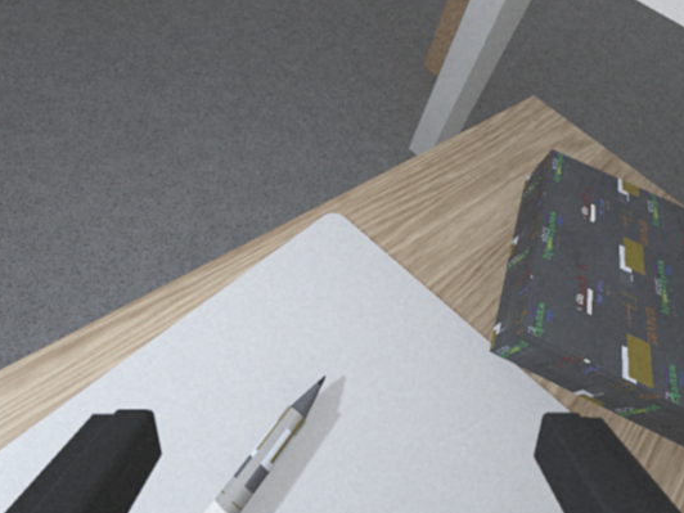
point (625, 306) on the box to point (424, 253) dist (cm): 18.1
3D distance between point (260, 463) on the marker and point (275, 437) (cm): 1.7
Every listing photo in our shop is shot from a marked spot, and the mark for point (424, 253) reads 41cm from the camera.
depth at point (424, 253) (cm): 41
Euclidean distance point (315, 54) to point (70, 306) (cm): 164.2
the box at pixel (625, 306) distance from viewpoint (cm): 33.6
